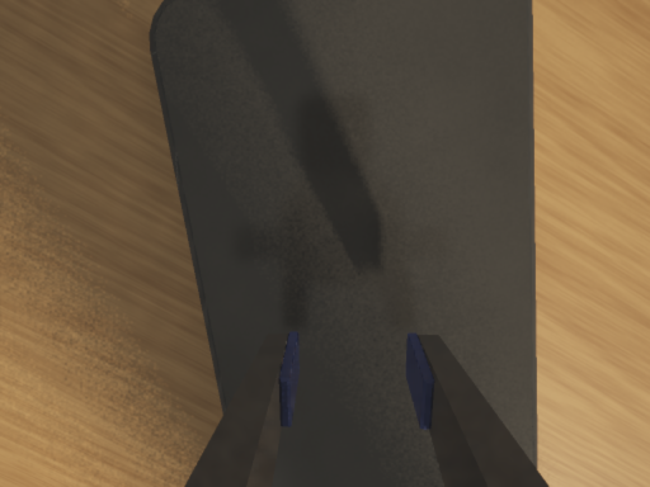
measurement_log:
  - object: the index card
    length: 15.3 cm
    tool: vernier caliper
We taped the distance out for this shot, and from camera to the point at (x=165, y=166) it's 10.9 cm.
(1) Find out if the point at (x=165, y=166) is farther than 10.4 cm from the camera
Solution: Yep
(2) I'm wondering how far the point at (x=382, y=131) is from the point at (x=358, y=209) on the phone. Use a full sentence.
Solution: The 3D distance between the point at (x=358, y=209) on the phone and the point at (x=382, y=131) comes to 1.9 cm.
